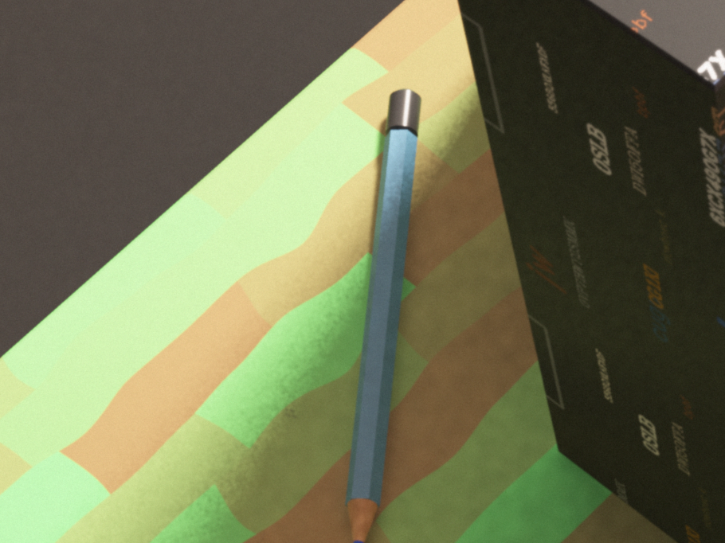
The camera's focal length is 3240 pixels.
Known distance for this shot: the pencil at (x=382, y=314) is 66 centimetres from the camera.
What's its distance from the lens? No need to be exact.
66 centimetres
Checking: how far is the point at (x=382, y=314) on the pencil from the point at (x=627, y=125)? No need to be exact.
16 centimetres
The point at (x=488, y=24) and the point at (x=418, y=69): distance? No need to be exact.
18 centimetres
